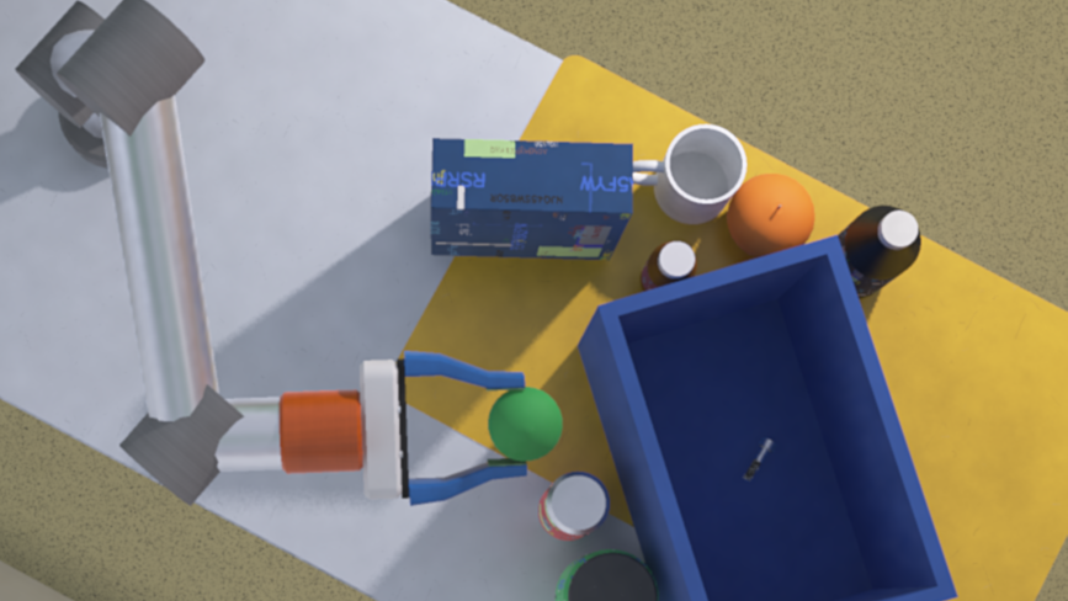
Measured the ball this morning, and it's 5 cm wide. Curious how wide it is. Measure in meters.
0.05 meters
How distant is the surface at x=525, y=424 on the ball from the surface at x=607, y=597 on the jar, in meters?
0.21 meters
